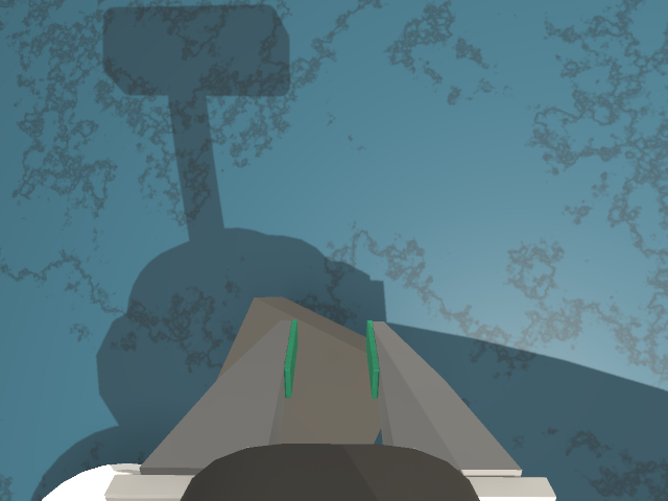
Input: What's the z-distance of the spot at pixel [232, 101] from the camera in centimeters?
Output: 26.6 centimeters
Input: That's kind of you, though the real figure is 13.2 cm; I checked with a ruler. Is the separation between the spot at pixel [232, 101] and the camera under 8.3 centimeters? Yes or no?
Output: no
